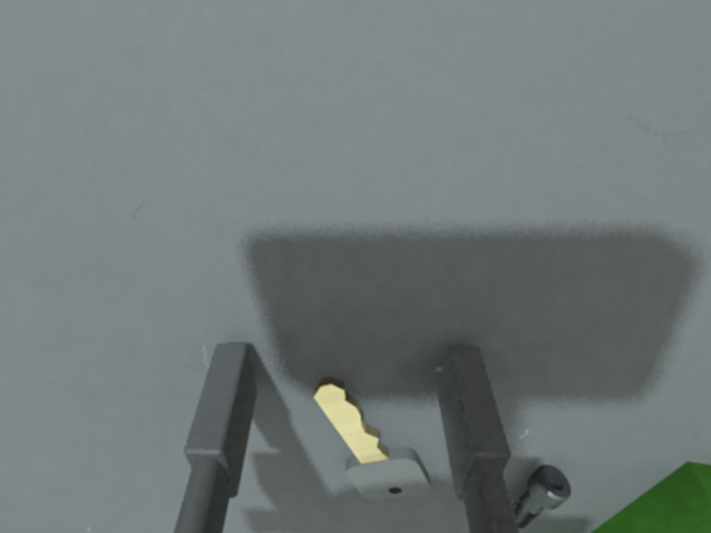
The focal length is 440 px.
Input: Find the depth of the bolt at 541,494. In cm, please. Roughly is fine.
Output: It's 12 centimetres away.
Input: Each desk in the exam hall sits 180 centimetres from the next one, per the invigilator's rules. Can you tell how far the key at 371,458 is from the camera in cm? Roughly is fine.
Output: Somewhere near 12 centimetres.
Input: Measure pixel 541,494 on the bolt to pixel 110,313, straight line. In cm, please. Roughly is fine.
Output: It comes to 11 centimetres.
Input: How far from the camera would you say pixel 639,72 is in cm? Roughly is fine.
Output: That's 6 centimetres.
